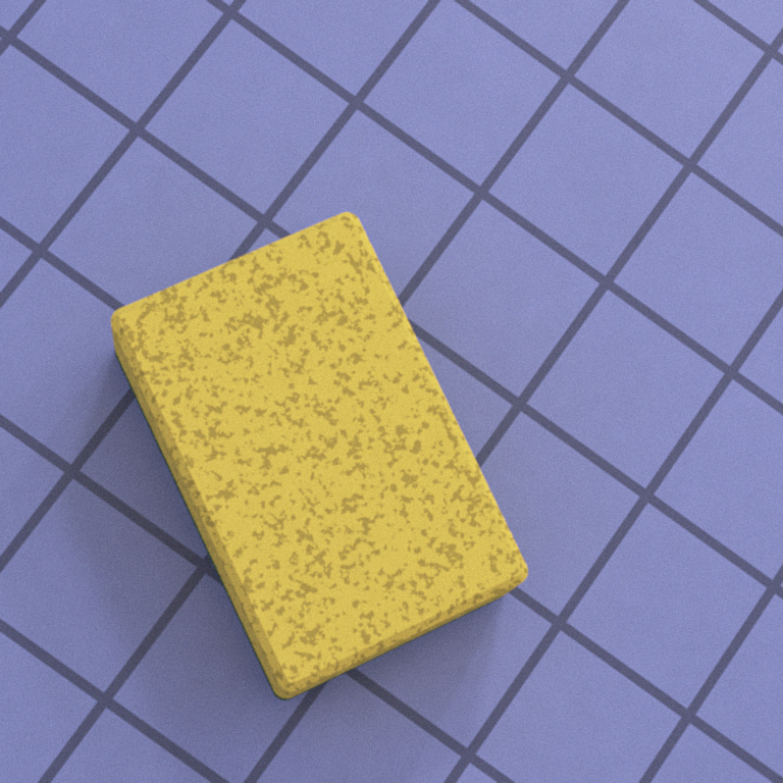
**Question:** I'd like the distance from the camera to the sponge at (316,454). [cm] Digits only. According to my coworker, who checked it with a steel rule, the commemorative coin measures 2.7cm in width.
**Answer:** 52.6

